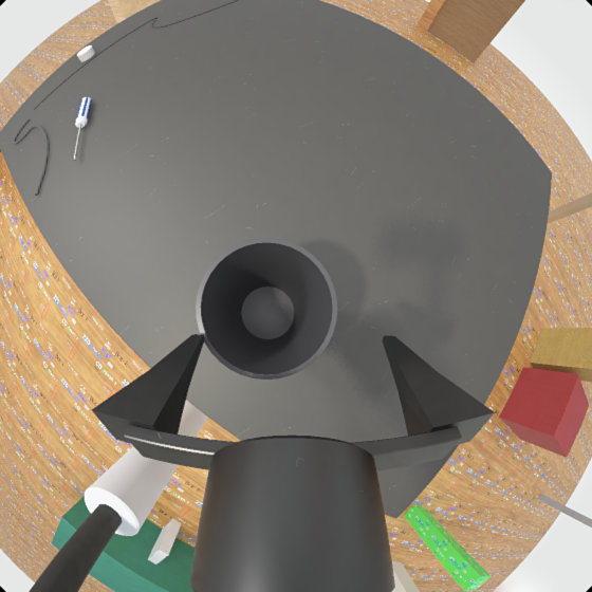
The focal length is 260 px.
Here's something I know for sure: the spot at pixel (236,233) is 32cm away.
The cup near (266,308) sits 31cm from the camera.
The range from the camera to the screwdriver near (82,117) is 28.9cm.
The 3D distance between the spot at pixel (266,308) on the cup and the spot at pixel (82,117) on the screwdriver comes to 52.1cm.
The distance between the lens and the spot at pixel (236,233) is 32cm.
